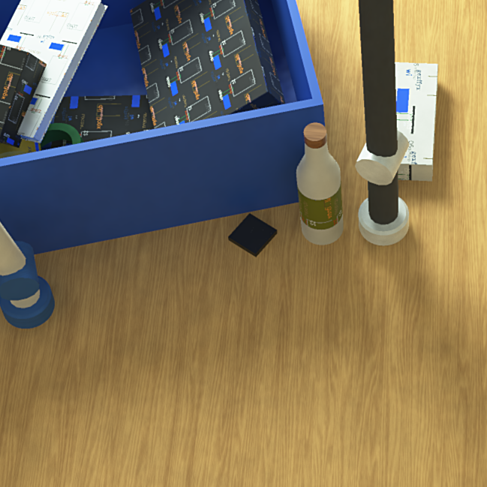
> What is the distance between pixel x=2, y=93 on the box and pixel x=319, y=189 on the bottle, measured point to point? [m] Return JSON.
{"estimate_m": 0.45}
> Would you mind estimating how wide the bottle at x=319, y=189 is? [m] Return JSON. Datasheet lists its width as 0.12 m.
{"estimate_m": 0.12}
